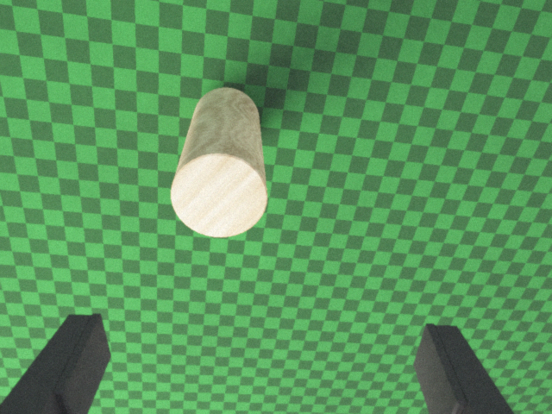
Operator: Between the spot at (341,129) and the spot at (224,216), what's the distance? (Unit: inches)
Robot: 4.1
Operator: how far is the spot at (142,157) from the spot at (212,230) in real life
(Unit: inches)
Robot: 3.8
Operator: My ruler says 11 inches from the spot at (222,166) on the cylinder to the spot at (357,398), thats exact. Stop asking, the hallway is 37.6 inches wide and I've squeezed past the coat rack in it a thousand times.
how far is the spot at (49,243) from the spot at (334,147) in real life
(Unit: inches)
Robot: 6.9
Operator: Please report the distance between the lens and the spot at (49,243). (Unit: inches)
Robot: 9.9
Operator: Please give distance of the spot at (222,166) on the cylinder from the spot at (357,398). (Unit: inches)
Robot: 11
